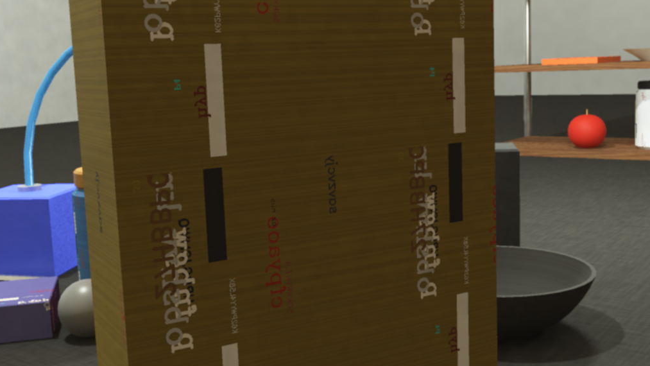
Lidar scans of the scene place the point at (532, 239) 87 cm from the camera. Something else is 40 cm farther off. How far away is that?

127 cm

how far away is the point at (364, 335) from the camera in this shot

38 cm

